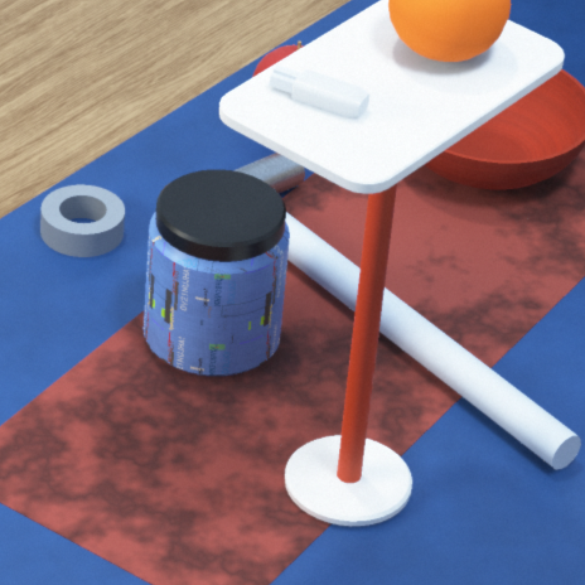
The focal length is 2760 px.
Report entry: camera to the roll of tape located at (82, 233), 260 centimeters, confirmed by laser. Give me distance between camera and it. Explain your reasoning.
Distance ≈ 260.0 cm (from the question)
Answer: 260.0 cm
